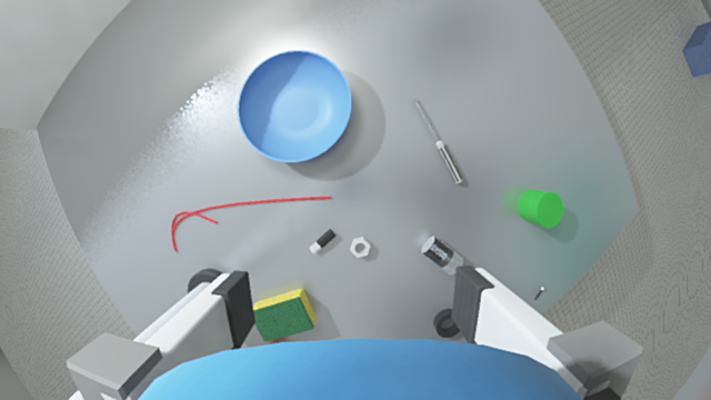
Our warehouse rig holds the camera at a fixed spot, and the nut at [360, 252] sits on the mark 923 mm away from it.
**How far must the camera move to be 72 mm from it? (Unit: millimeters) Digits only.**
851

